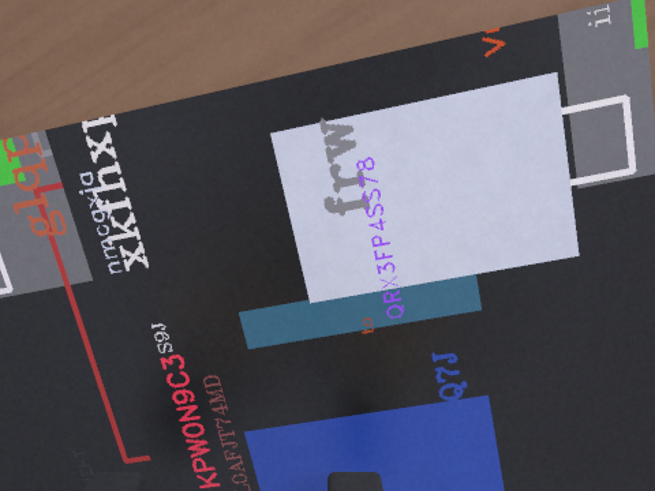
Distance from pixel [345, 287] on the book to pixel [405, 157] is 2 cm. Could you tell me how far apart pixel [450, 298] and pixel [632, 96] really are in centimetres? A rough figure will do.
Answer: 3 cm
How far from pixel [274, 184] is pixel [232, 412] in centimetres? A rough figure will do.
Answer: 4 cm
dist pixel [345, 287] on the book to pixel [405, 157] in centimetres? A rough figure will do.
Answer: 2 cm
